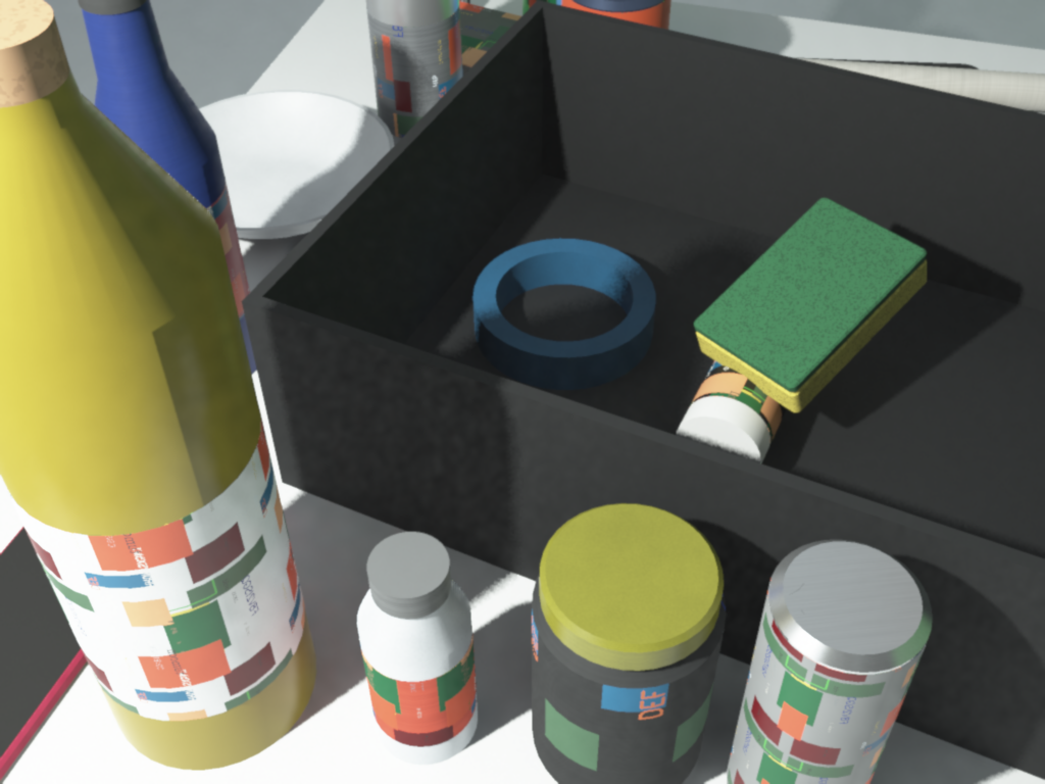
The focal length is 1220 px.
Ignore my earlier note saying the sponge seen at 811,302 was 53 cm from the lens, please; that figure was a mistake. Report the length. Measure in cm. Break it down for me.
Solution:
Depth ≈ 59.6 cm
Edges: (740, 373), (882, 227)
Apparent size = √((882 − 740)² + (373 − 227)²) = 204 px
True size = depth × apparent size / focal length = 59.6 × 204 / 1220 = 10.0 cm
